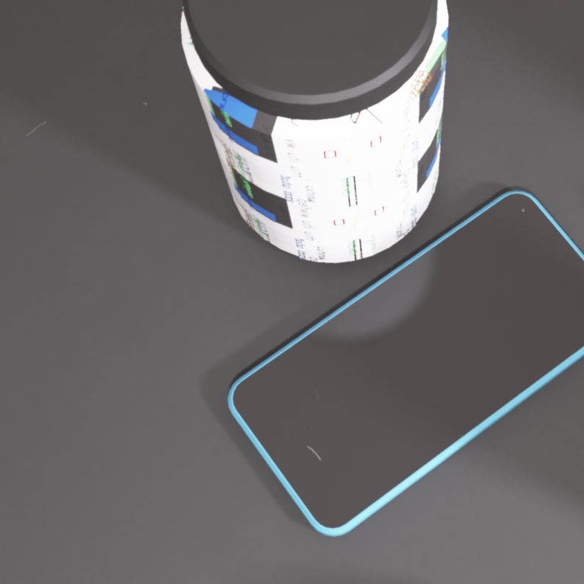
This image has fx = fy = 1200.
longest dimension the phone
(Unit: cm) It's 15.1 cm long.
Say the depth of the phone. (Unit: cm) Approximately 47.4 cm.
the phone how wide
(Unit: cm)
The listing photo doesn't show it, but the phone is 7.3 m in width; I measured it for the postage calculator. It looks closer to 7.3 cm, so I'd double-check that 7.3 m.
